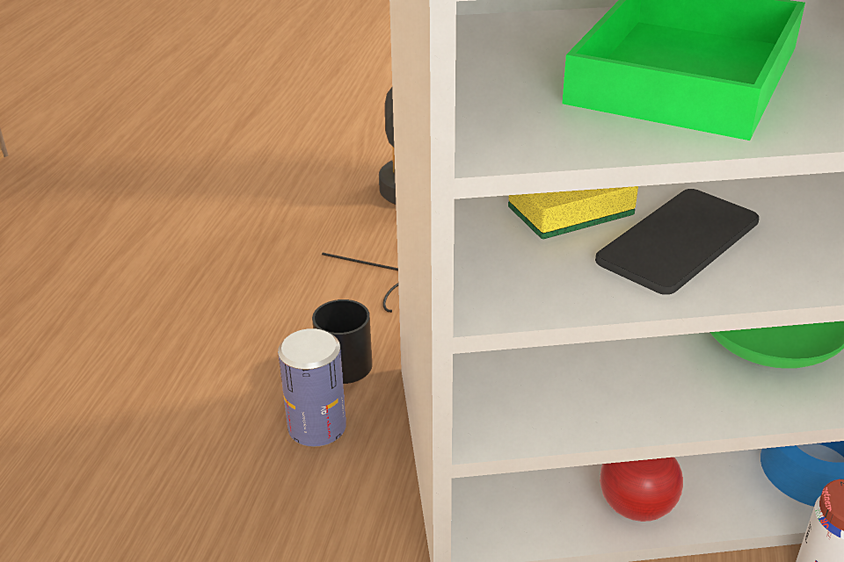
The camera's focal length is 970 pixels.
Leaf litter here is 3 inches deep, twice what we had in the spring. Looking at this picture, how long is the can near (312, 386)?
about 5.2 inches
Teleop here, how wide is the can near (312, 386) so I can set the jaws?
about 2.5 inches
